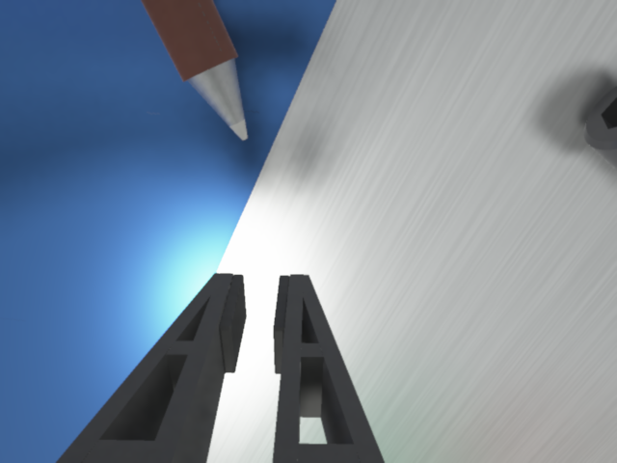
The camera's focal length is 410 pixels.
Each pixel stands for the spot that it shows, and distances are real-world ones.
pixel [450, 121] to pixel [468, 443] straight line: 134 millimeters
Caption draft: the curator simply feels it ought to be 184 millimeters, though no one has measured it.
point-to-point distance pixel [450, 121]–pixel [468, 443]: 134 millimeters
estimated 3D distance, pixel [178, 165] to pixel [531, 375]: 150 millimeters
